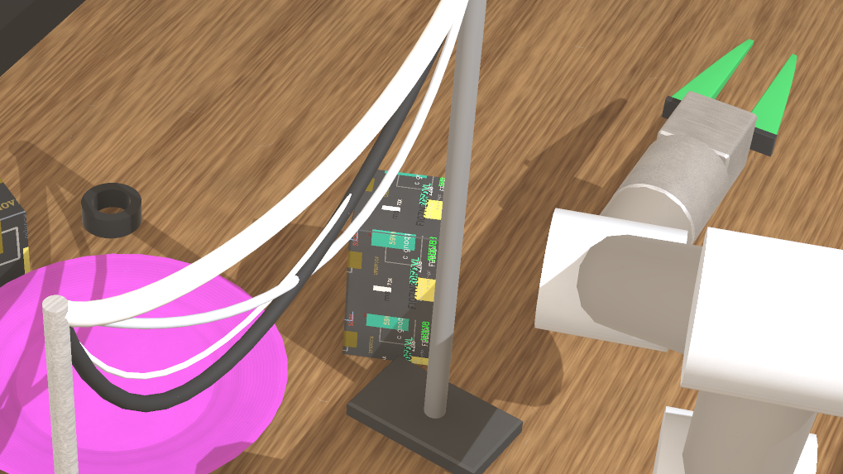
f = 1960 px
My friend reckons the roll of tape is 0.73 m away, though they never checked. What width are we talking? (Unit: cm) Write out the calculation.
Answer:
Depth ~ 162.4 cm
Edge pixels: (81, 210), (141, 210)
Apparent span = 141 - 81 = 60 px
Actual span = depth * apparent span / focal length = 162.4 * 60 / 1960 = 5.0 cm
